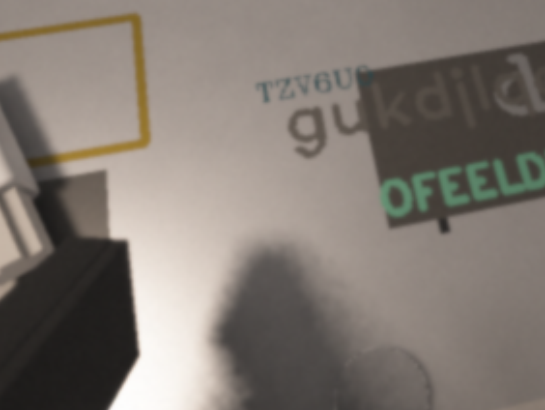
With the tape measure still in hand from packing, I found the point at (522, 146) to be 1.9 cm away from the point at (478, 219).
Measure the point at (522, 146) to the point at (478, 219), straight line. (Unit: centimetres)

1.9 cm

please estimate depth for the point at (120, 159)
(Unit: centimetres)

13.2 cm

